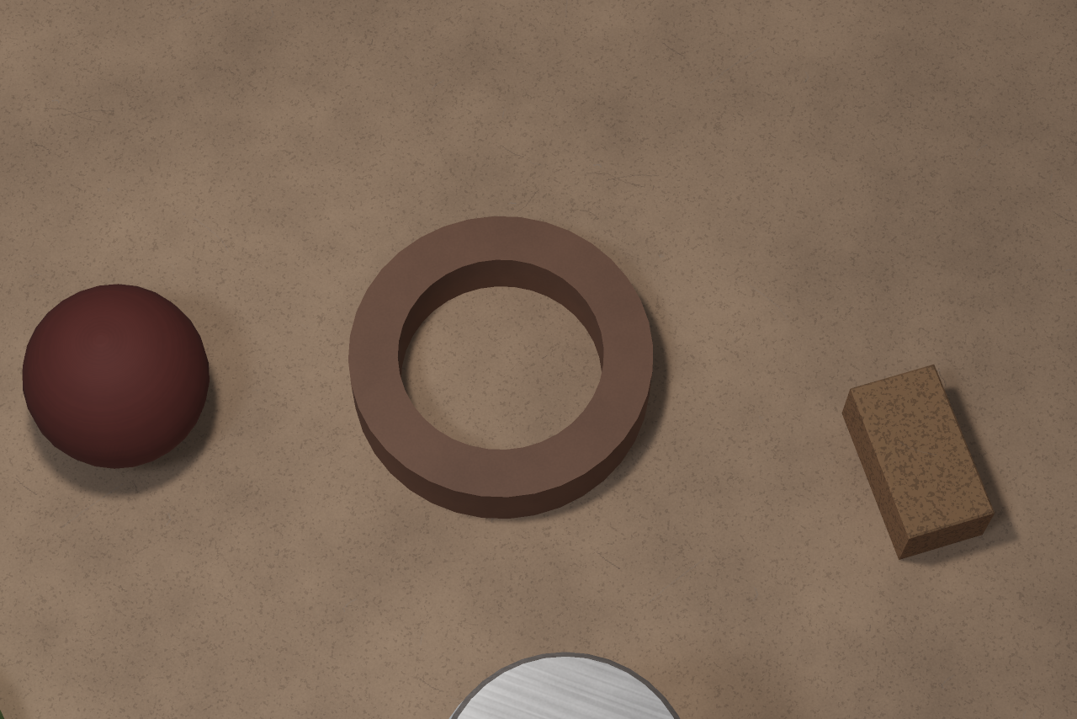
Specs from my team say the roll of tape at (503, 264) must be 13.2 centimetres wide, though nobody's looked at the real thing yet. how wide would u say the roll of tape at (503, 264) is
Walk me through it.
Depth ~ 84.5 cm
Edge pixels: (349, 367), (652, 367)
Apparent span = 652 - 349 = 303 px
Focal length ~ 2300 px
Actual span = depth * apparent span / focal length = 84.5 * 303 / 2300 = 11.1 cm
